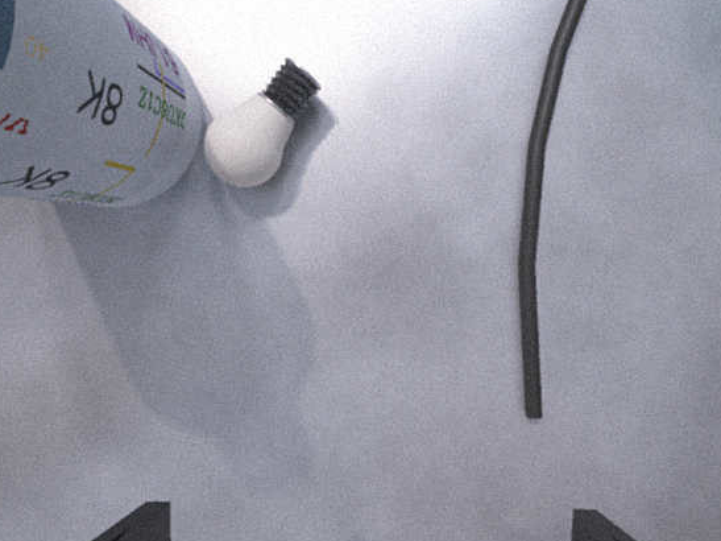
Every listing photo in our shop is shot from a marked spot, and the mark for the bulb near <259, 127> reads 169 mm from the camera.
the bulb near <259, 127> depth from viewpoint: 169 mm
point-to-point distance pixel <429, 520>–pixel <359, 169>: 144 mm
